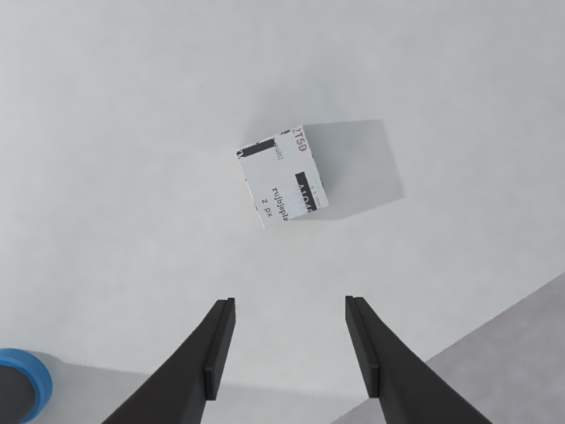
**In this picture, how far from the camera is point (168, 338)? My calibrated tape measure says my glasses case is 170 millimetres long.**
496 millimetres

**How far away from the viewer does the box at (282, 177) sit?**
418 millimetres

